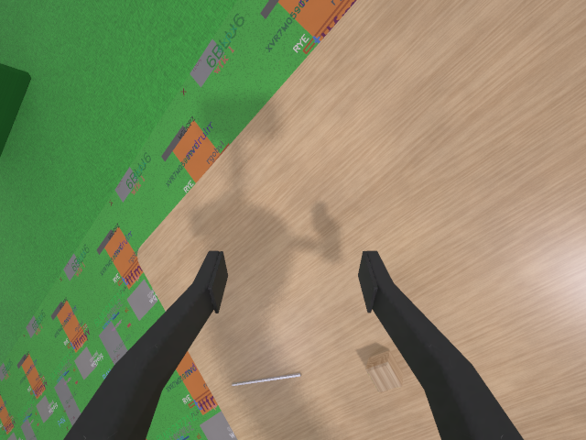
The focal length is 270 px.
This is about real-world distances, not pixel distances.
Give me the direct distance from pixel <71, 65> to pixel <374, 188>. 178.9 cm.
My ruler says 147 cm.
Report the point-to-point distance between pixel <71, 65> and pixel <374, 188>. 147 cm.
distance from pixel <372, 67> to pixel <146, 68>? 103.6 cm.
